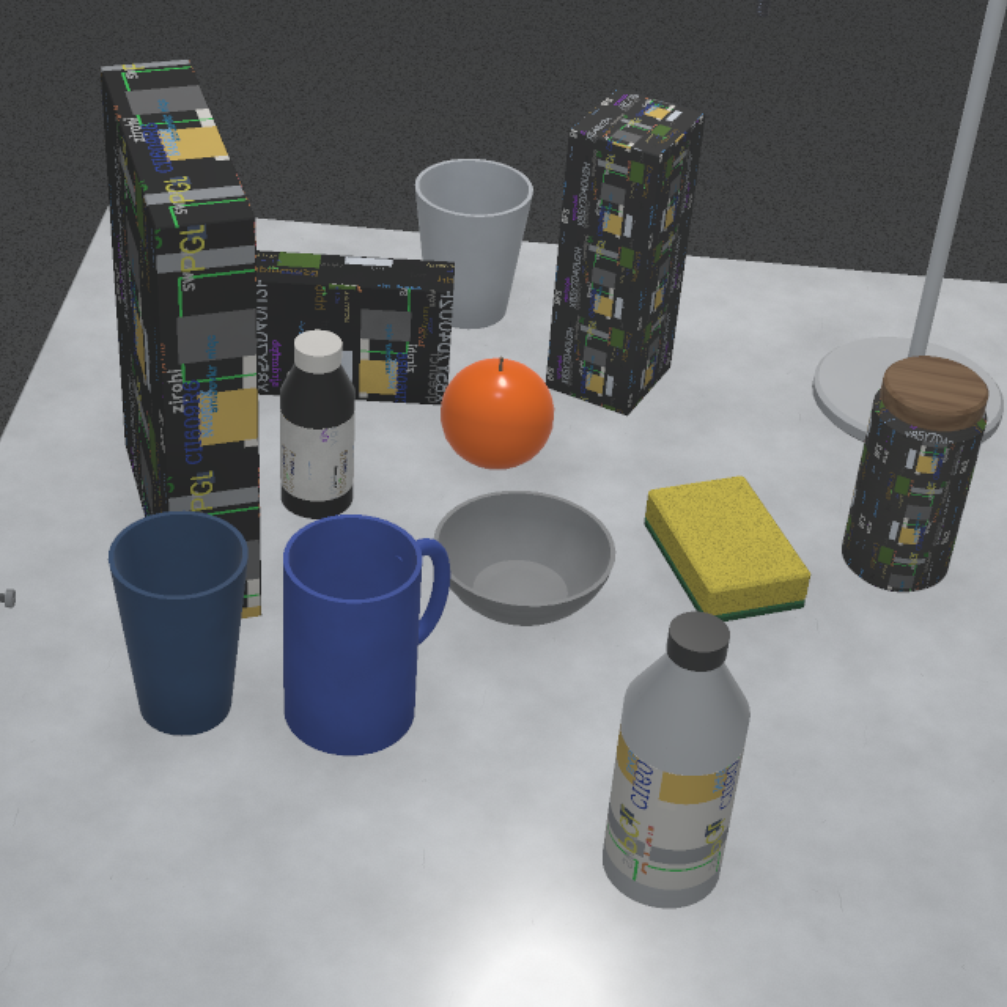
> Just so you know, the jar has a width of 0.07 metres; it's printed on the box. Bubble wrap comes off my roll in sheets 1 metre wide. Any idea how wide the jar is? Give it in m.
0.07 metres.
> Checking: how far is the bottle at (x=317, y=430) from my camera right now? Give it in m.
1.33 metres.
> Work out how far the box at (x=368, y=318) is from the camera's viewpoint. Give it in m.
1.45 metres.
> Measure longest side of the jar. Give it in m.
0.16 metres.
